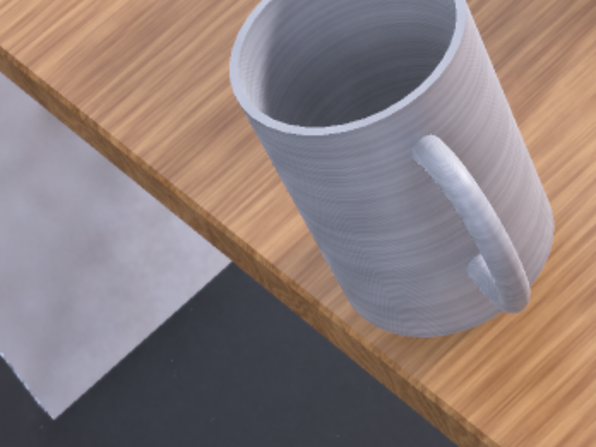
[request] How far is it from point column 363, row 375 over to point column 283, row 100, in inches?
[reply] 47.5 inches
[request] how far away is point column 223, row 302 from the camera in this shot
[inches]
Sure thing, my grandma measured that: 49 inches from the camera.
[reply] 49 inches
